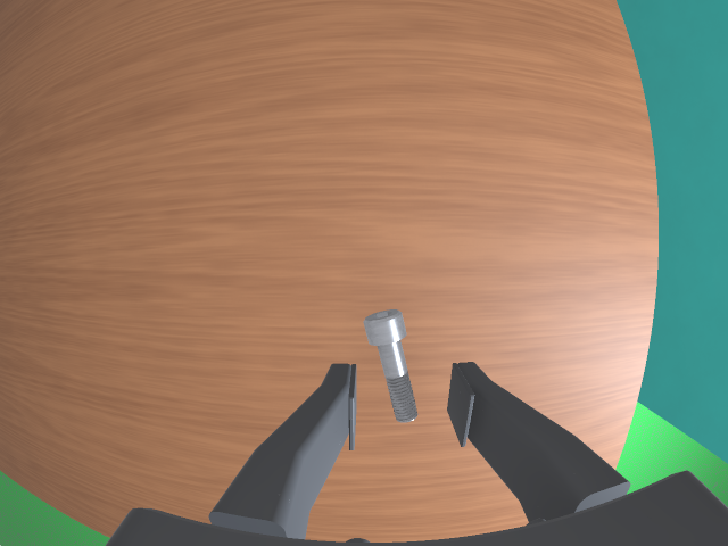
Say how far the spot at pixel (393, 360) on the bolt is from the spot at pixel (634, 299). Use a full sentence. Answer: From the spot at pixel (393, 360) on the bolt to the spot at pixel (634, 299) it is 15.6 centimeters.
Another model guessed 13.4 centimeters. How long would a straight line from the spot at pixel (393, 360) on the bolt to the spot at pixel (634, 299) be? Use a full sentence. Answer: The vector from the spot at pixel (393, 360) on the bolt to the spot at pixel (634, 299) has a length of 15.6 centimeters.
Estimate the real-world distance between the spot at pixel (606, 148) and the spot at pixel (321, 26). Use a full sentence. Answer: The vector from the spot at pixel (606, 148) to the spot at pixel (321, 26) has a length of 17.8 centimeters.
